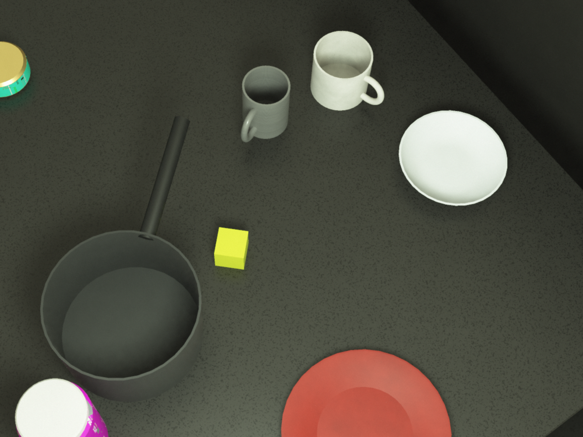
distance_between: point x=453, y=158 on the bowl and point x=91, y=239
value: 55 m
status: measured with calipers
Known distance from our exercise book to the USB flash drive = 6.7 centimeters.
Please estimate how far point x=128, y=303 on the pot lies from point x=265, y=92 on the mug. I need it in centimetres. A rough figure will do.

The distance is about 38 centimeters.

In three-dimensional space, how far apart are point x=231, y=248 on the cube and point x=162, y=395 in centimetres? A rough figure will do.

My estimate is 22 centimeters.

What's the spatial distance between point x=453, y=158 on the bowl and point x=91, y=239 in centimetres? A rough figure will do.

55 m can't be right. It looks like about 55 centimeters.

